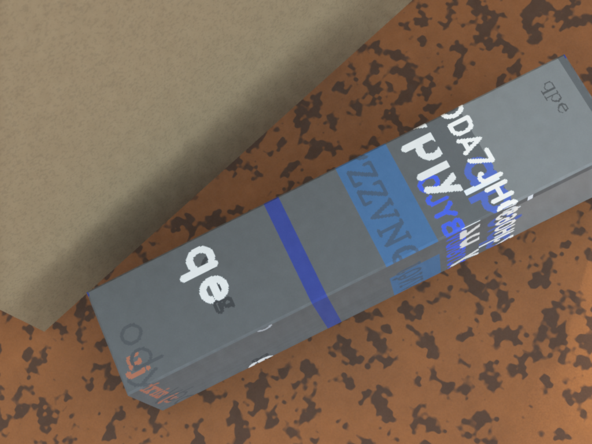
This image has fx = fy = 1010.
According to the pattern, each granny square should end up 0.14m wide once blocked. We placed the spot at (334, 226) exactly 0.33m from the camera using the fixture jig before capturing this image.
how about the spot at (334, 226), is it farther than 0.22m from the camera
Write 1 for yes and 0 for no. 1
